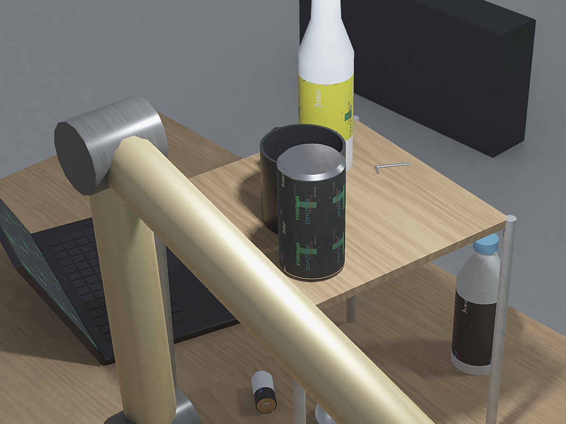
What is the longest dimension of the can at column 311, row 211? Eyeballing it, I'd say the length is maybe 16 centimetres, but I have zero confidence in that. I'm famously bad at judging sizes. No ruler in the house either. around 13 centimetres
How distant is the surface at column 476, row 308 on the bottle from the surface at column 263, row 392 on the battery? around 28 centimetres
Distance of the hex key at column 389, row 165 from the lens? around 144 centimetres
